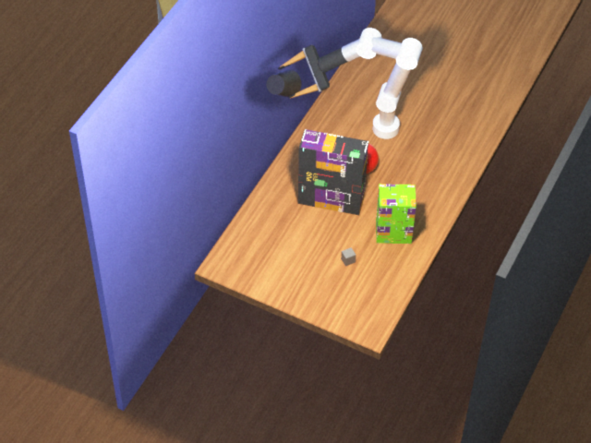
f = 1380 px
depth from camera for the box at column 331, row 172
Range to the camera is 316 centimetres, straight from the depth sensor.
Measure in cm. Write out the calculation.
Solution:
Depth ≈ 316.0 cm, as given
So the depth is 316.0 cm.
